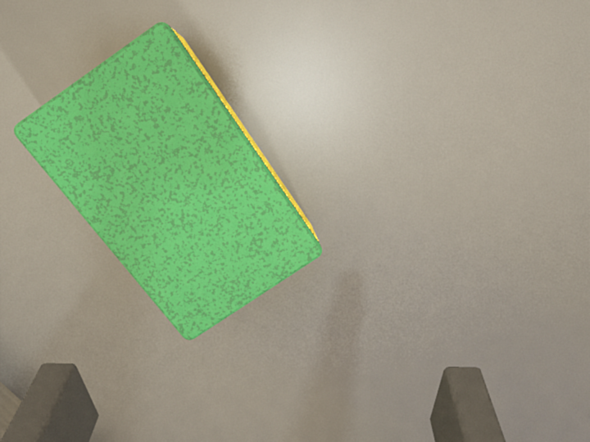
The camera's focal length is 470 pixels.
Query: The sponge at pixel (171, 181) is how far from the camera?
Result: The distance from the camera to the sponge at pixel (171, 181) is 14.5 cm.
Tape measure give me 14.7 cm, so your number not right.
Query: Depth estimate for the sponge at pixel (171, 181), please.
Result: The scene depth at the sponge at pixel (171, 181) is 14.7 cm.
